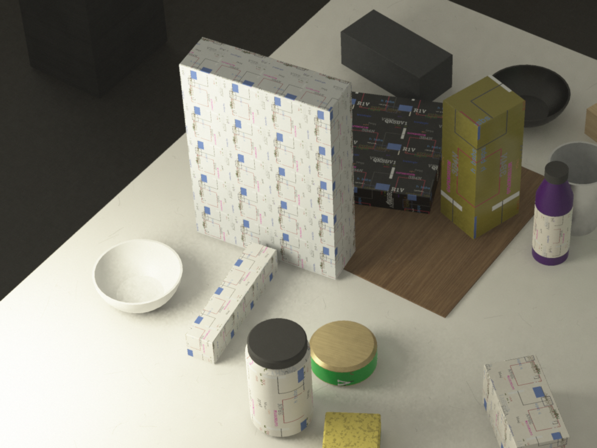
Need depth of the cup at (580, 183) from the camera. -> 2.53m
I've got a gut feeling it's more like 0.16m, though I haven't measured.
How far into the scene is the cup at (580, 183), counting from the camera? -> 2.53m
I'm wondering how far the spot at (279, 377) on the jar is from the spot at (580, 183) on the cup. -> 0.56m
